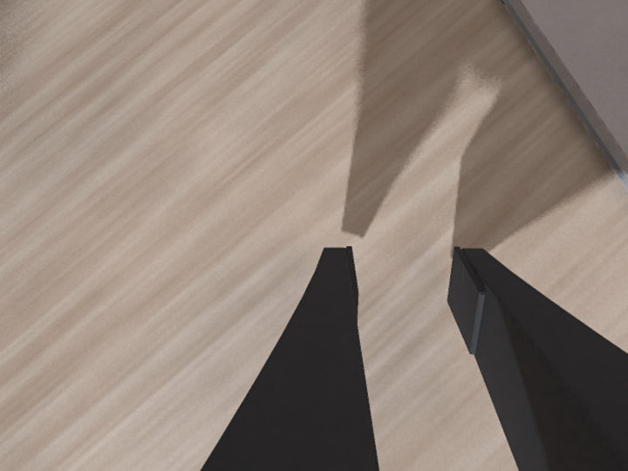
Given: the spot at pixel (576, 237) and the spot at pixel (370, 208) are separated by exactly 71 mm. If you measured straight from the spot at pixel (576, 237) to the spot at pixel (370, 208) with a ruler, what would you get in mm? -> 71 mm.
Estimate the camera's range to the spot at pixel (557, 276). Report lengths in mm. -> About 174 mm.
